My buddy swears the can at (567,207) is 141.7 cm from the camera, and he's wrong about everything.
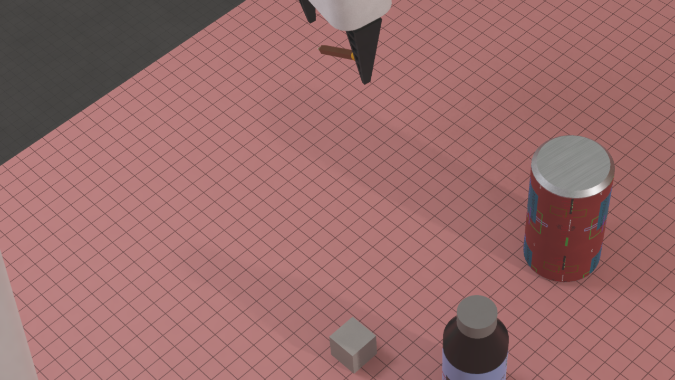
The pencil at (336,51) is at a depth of 107.7 cm.
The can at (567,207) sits 103.1 cm from the camera.
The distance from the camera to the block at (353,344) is 105.3 cm.
